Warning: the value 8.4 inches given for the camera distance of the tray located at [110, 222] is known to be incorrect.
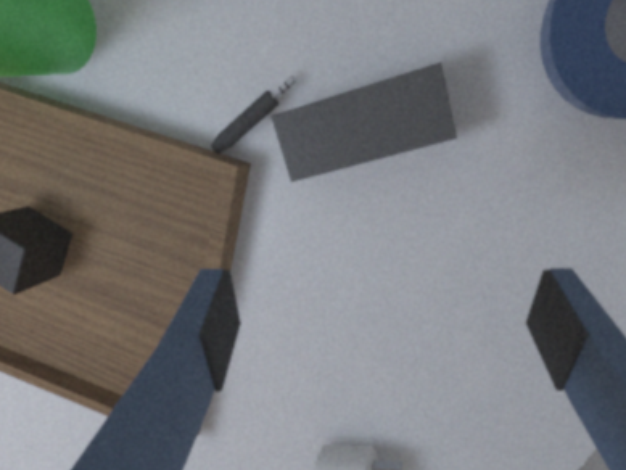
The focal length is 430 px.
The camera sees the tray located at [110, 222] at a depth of 10.1 inches.
